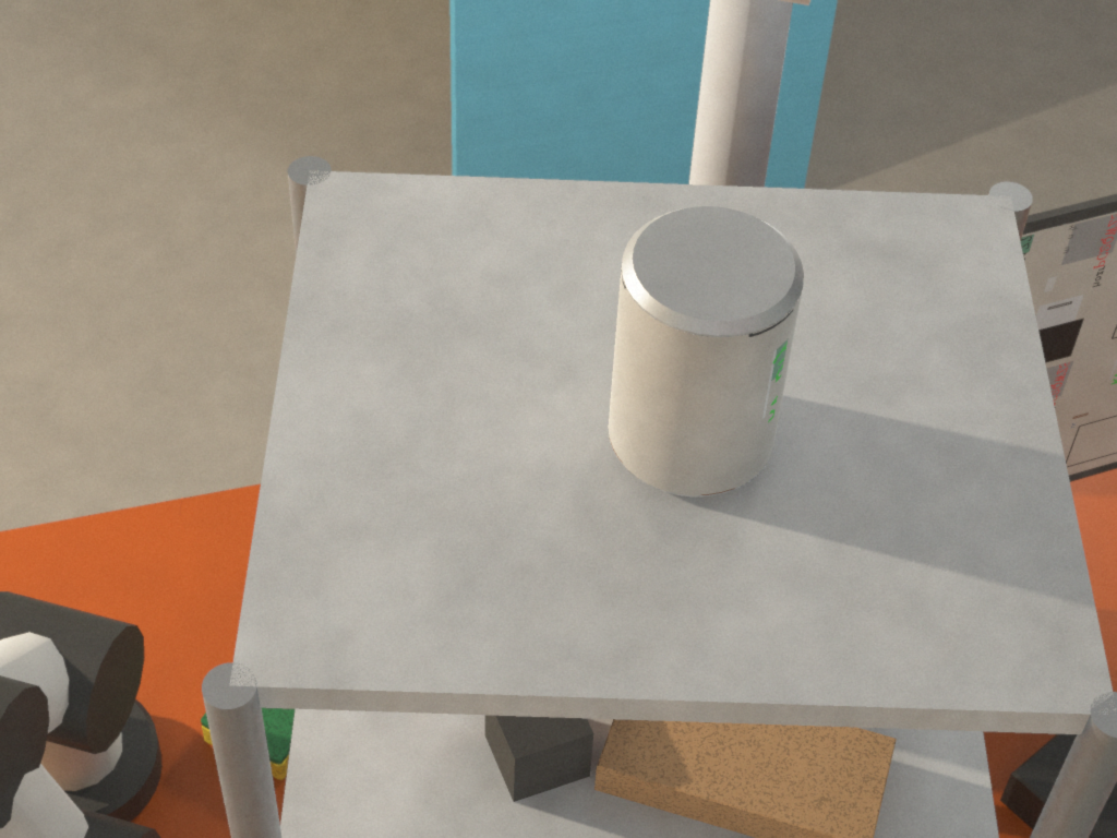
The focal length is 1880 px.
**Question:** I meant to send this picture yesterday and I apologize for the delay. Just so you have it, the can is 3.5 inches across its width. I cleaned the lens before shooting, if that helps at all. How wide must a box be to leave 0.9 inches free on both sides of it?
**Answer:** 5.3 inches

